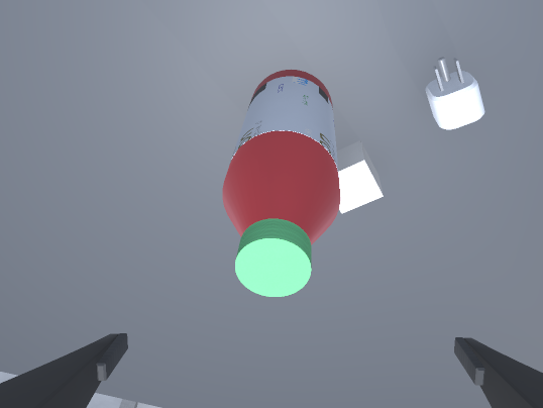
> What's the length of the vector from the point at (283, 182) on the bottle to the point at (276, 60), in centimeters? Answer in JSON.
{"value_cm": 13.7}
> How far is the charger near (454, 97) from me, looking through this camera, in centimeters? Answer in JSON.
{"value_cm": 27.5}
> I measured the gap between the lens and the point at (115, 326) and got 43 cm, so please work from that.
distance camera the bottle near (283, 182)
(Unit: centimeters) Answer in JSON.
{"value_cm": 18.7}
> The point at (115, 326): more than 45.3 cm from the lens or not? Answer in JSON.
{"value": false}
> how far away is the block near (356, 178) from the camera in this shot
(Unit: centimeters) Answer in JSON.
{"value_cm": 29.3}
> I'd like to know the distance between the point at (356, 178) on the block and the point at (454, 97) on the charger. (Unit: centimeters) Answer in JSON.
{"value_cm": 7.5}
